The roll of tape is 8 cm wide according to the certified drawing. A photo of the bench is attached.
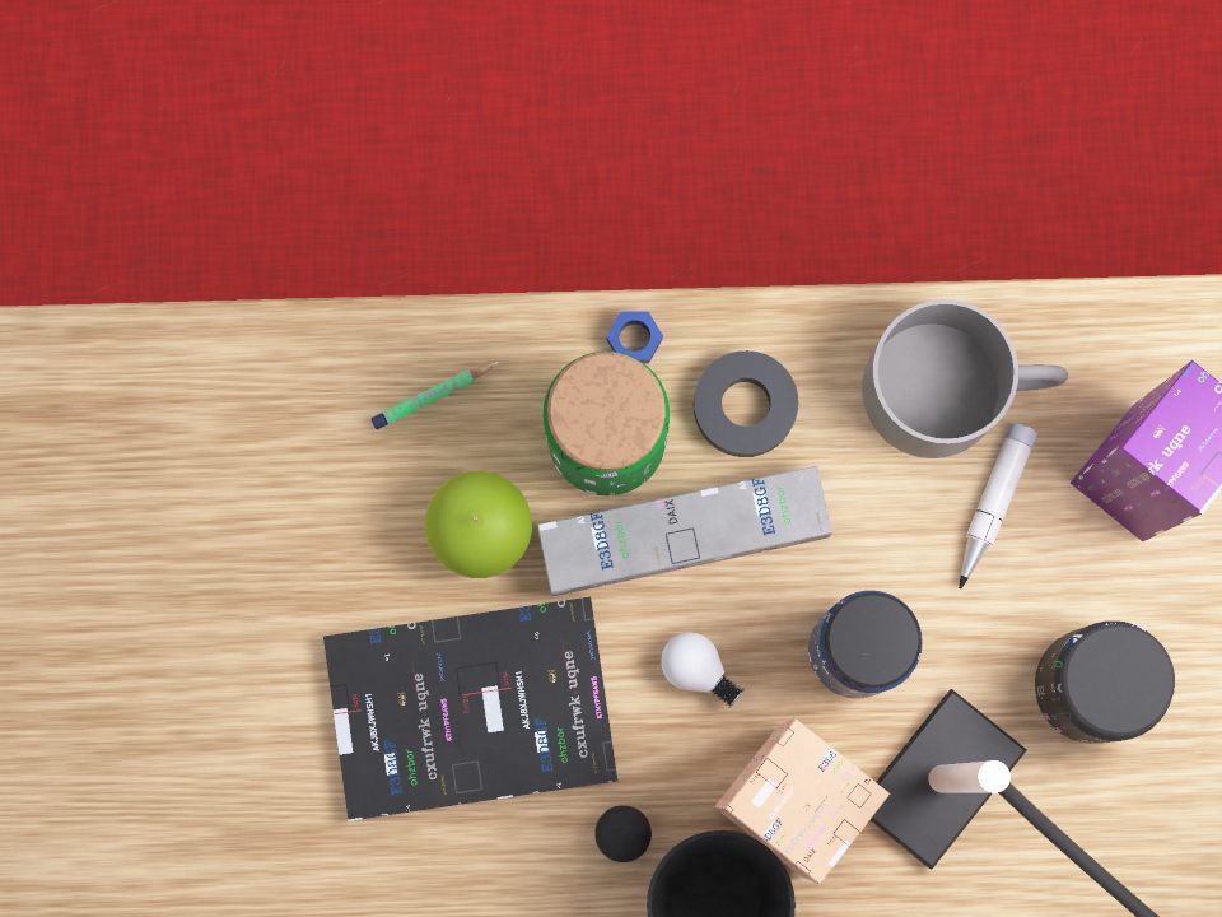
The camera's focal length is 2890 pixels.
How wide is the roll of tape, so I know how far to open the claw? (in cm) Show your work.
True size ≈ 8.0 cm (as stated)
Answer: 8.0 cm
